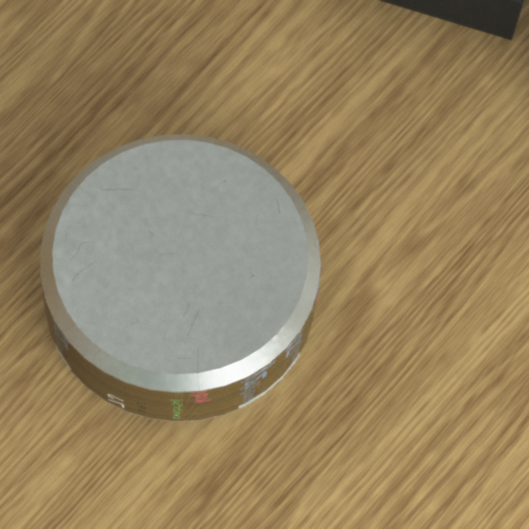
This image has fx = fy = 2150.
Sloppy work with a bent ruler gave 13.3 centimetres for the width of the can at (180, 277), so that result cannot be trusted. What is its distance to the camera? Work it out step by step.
Actual size ≈ 8.4 cm
Edge pixels: (41, 284), (319, 271)
Apparent size = √((319 − 41)² + (284 − 271)²) = 278 px
Depth = focal length × actual size ÷ apparent size = 2150 × 8.4 ÷ 278 = 65.0 cm
